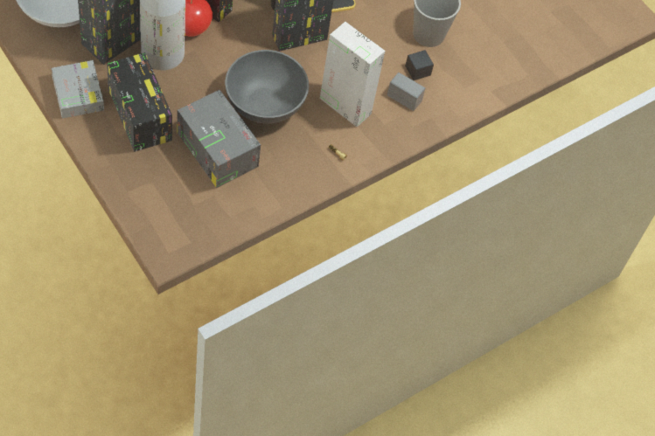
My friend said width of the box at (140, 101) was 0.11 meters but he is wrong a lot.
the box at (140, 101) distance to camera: 2.26 meters
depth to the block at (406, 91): 2.33 meters
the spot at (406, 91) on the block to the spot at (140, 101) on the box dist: 0.45 meters
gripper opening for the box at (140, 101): 0.08 meters
